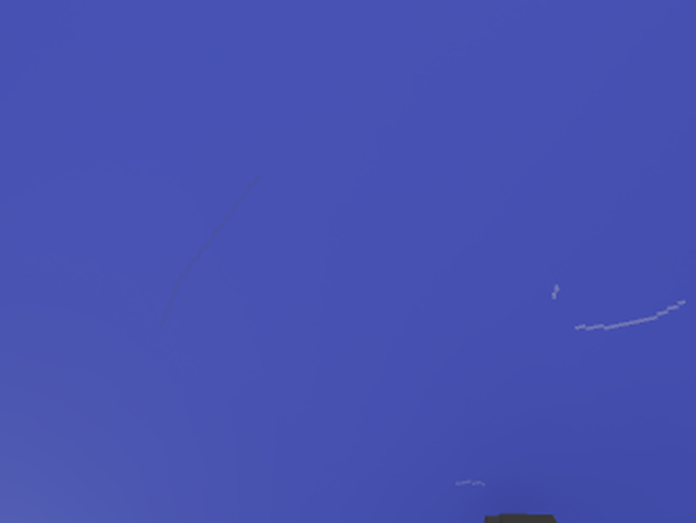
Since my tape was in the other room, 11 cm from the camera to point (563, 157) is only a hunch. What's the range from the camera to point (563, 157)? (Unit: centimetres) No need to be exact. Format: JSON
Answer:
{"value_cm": 14}
